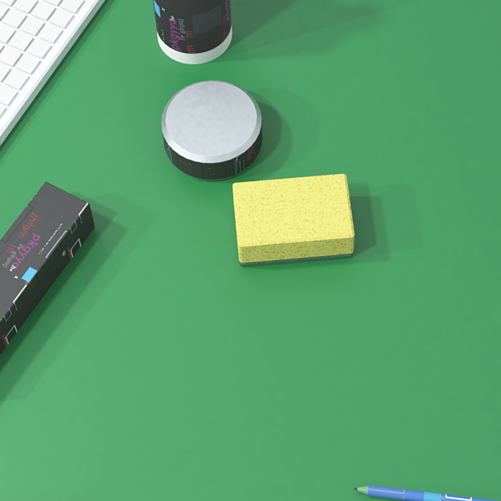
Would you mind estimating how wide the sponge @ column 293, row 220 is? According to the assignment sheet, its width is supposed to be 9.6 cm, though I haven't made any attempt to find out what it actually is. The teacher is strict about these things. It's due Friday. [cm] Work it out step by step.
Depth ≈ 116.6 cm
Opposite edges: (236, 225), (351, 215)
Apparent span = sqrt((351 - 236)^2 + (225 - 215)^2) = 115 px
Focal length ≈ 1450 px
Physical span = depth * apparent span / focal length = 116.6 * 115 / 1450 = 9.2 cm
